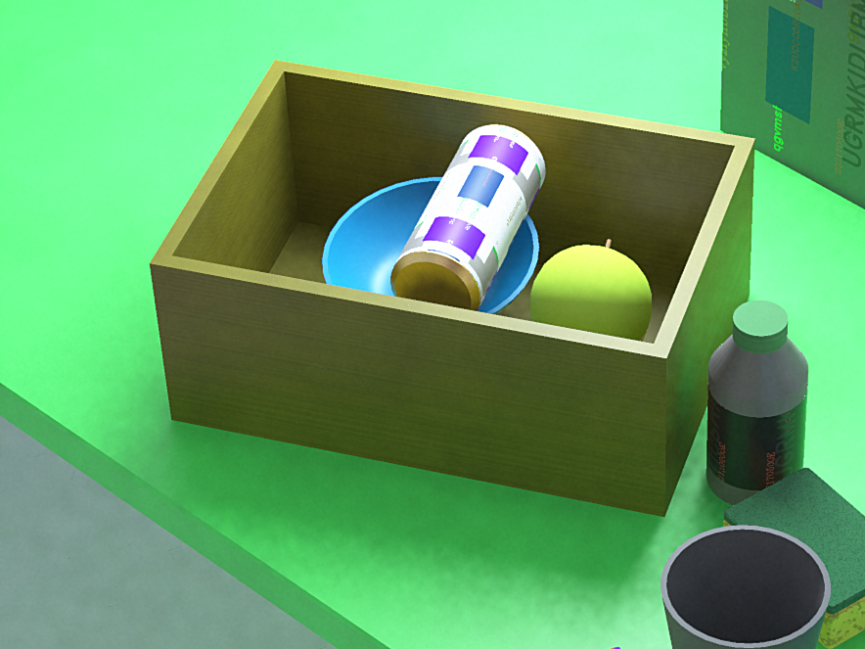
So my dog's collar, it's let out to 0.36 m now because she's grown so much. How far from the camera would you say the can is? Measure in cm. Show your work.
Physical span ≈ 5.2 cm
Opposite edges: (431, 200), (512, 242)
Span in the image = √((512 − 431)² + (242 − 200)²) = 91 px
Focal length ≈ 2970 px
Distance = focal length × physical span / span in the image = 2970 × 5.2 / 91 = 169.7 cm
